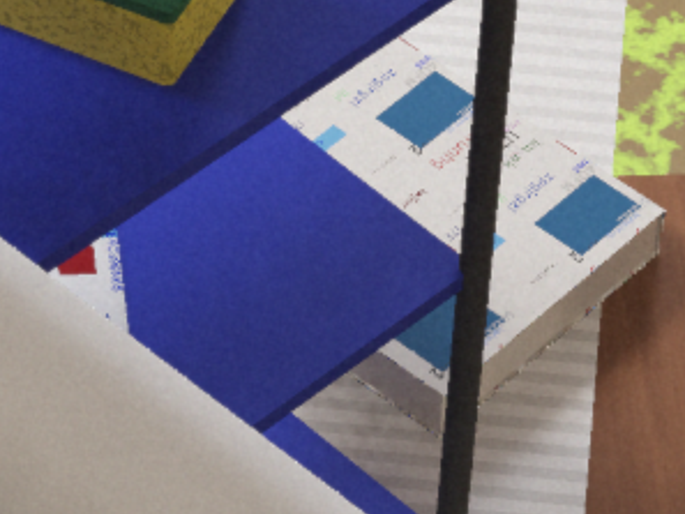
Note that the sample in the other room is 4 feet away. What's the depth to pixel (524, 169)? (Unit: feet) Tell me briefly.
Roughly 6.9 feet.
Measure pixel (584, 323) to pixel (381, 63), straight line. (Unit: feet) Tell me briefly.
Close to 0.5 feet.
